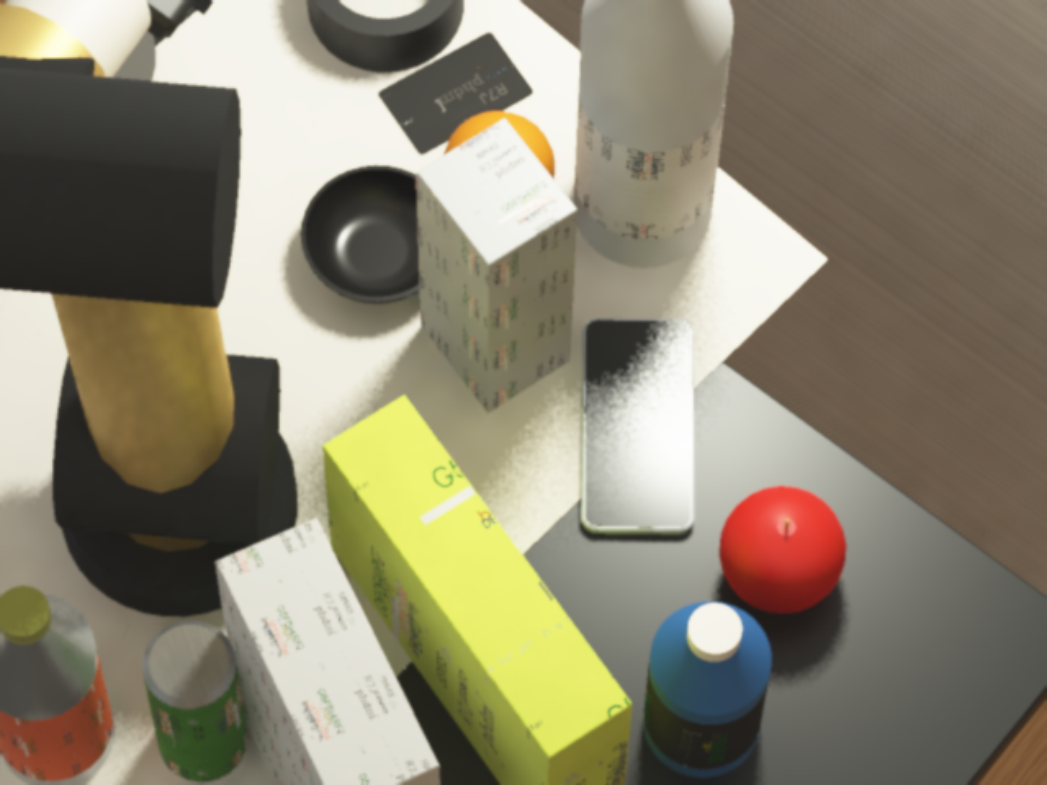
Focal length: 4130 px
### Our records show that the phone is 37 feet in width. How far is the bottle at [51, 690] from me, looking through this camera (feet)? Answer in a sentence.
I'd estimate 7.6 feet.

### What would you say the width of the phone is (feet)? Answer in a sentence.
I think there's been a mix-up: it looks like 0.2 feet, not 37 feet.

